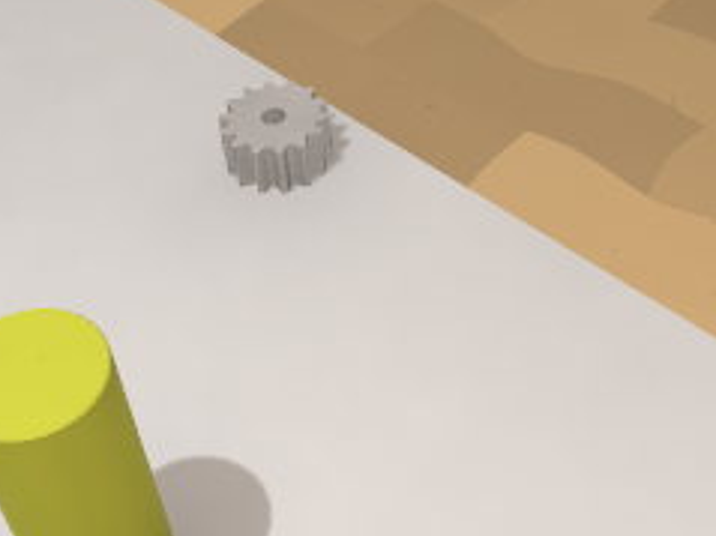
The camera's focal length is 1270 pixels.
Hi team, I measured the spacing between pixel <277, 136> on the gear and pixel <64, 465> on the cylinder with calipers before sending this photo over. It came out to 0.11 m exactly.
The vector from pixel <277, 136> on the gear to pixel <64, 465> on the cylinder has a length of 0.11 m.
